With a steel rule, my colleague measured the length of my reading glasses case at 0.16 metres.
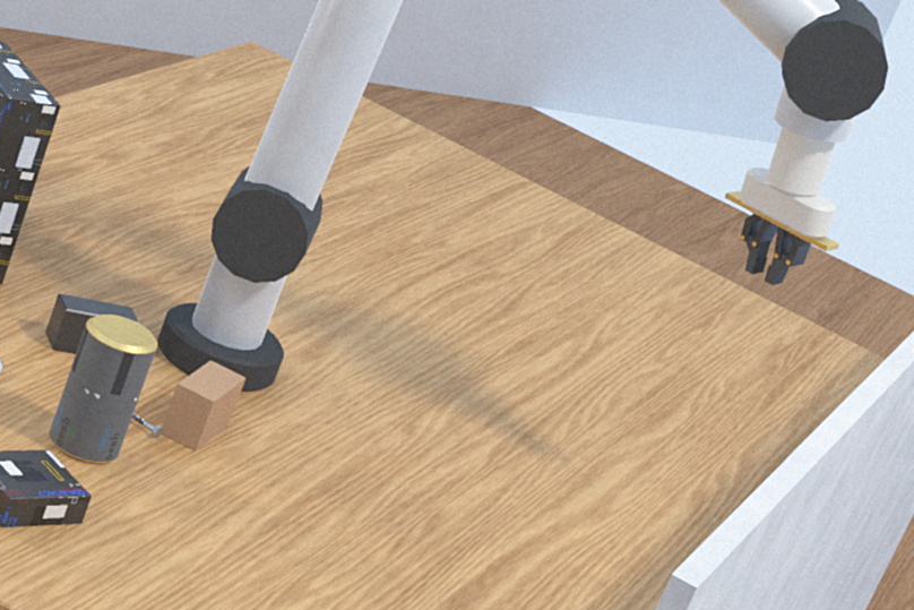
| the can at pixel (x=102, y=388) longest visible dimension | 0.13 metres |
